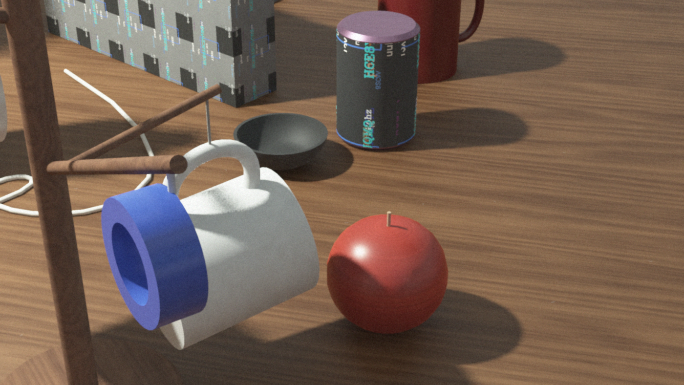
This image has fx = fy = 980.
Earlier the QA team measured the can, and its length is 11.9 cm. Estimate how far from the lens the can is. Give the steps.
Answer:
Real span = 11.9 cm, as given
Edges: (378, 10), (378, 150)
Span in pixels = 150 - 10 = 140 px
Distance from the camera = focal length × real span / span in pixels = 980 × 11.9 / 140 = 83.3 cm
